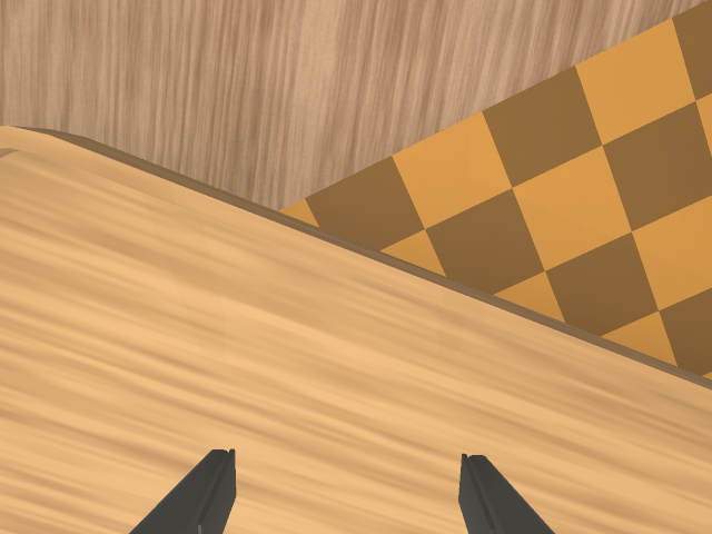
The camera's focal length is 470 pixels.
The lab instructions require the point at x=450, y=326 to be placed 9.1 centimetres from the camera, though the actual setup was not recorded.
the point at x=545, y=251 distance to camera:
13.6 centimetres
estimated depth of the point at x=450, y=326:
13.7 centimetres
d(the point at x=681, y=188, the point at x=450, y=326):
7.6 centimetres
